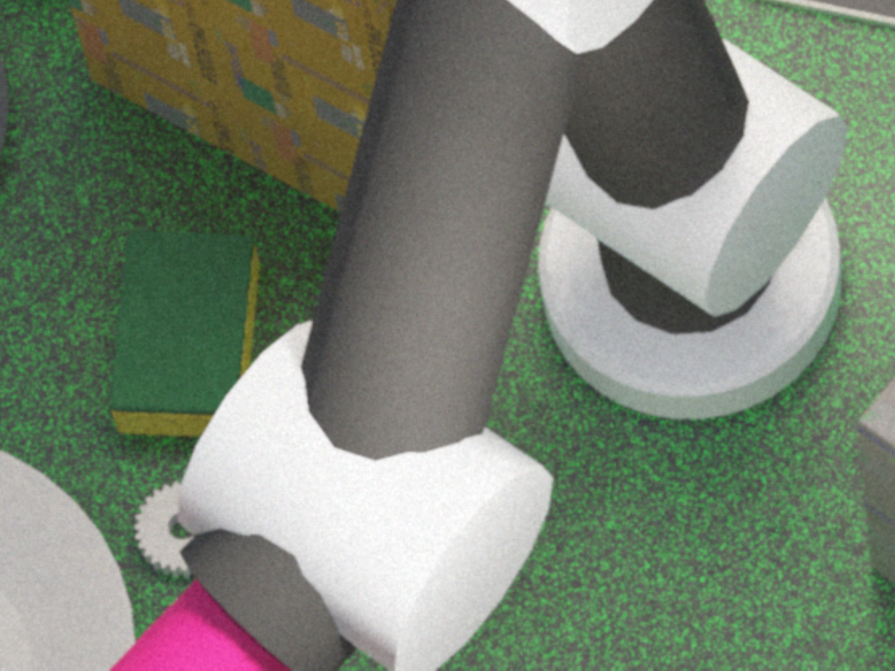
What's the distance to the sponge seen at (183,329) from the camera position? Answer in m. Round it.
The camera is 3.8 m from the sponge seen at (183,329).
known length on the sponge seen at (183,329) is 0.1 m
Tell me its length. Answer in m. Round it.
0.1 m end to end.
